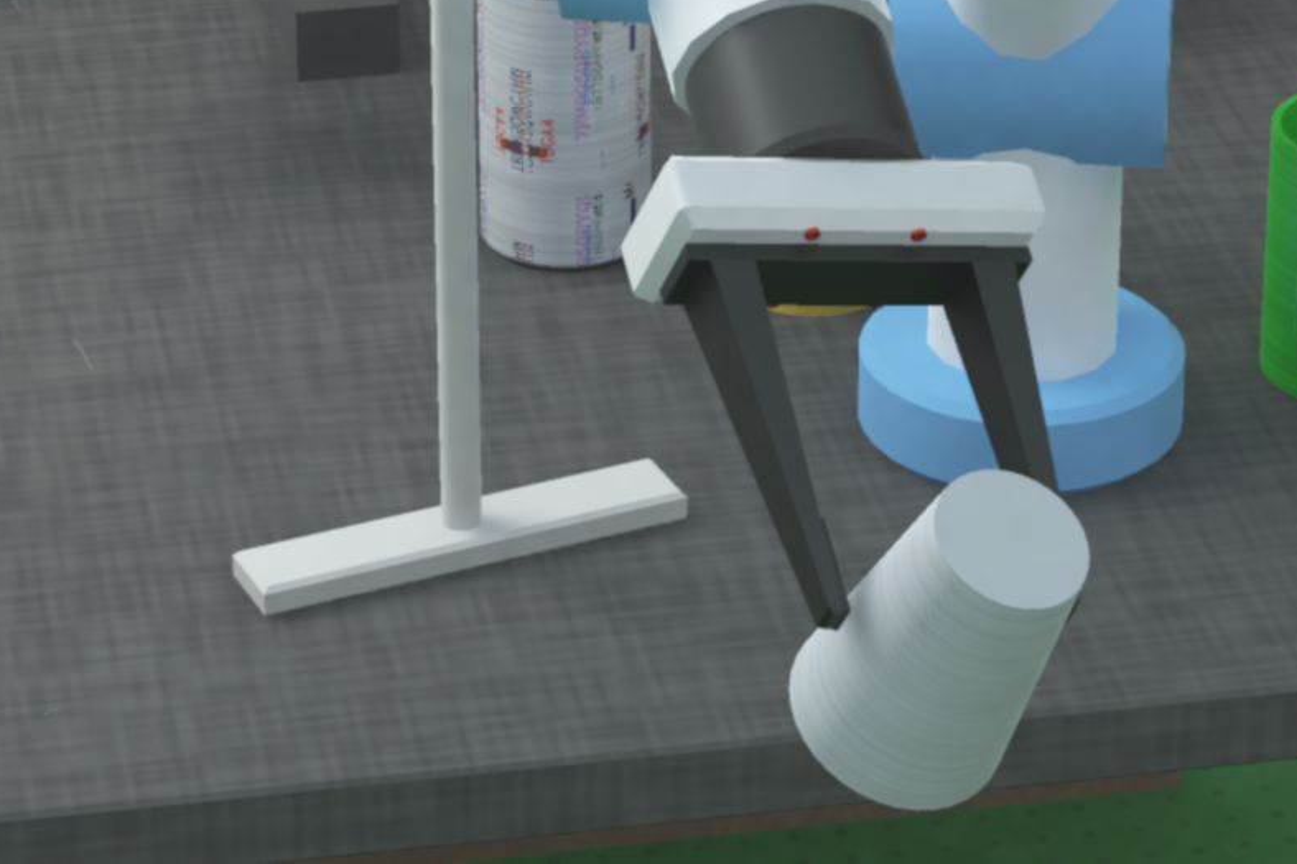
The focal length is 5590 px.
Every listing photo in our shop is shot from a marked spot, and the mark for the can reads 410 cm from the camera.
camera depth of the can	410 cm
